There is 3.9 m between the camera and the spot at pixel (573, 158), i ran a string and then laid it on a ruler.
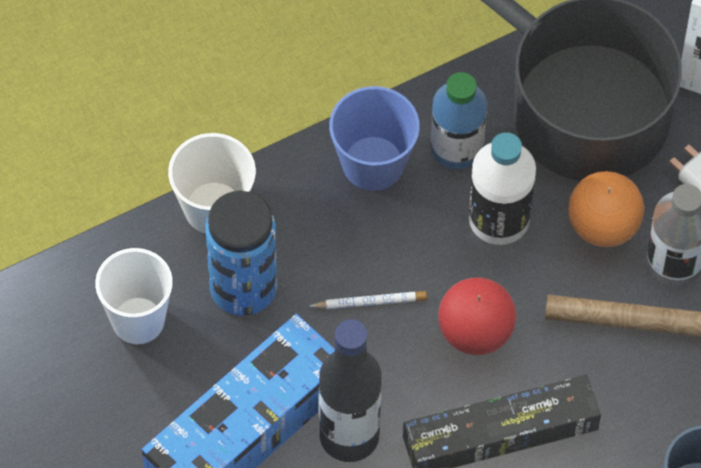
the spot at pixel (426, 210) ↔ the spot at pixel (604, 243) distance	0.21 m
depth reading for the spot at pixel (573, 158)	3.9 m
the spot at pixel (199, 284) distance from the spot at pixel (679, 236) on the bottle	0.55 m
